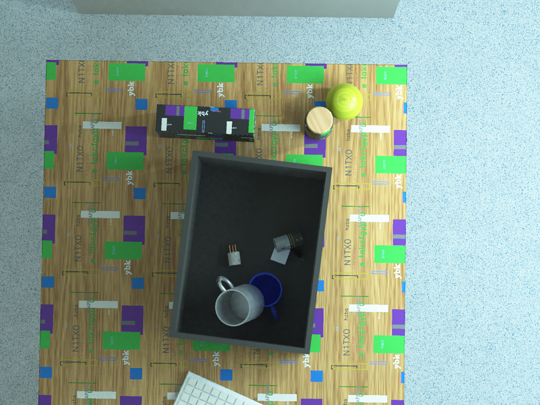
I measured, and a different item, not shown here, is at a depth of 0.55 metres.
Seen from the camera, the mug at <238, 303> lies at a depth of 3.93 metres.
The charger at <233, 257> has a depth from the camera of 4 metres.
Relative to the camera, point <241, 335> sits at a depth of 4.03 metres.
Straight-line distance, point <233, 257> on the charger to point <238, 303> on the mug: 0.12 metres.
